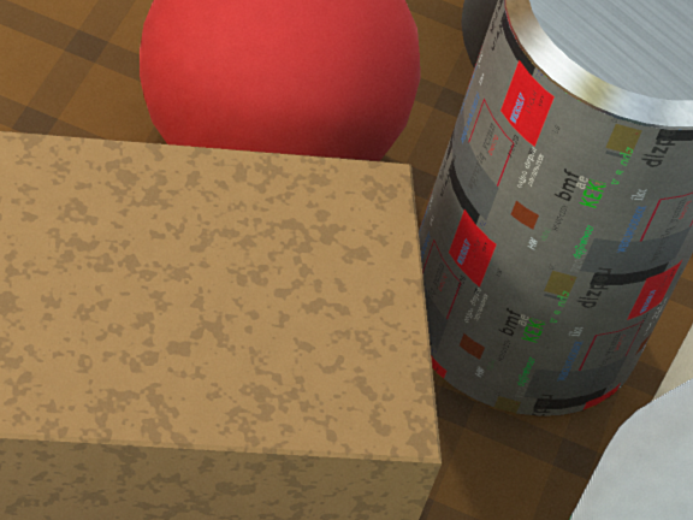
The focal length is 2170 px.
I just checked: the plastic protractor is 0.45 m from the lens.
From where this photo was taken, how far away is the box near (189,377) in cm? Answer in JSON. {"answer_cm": 46.9}
